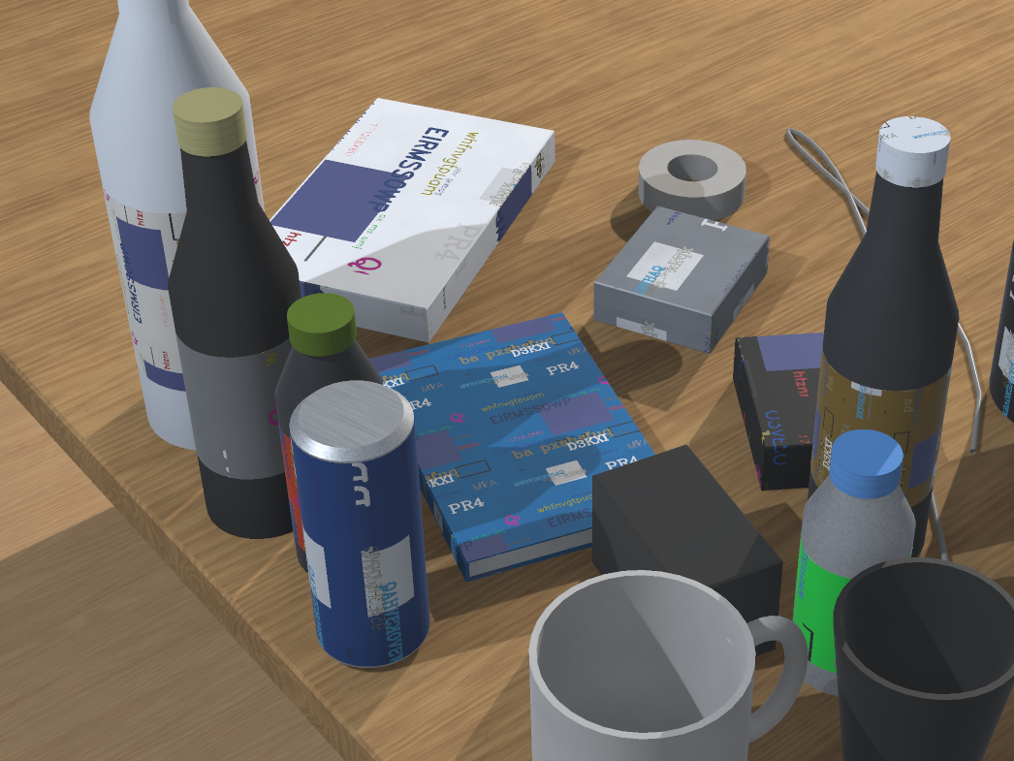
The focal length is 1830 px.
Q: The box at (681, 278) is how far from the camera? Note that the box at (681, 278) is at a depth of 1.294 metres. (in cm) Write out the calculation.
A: Distance from the camera ≈ 129.4 cm (your figure)
No estimate is needed, so the answer is 129.4 cm.
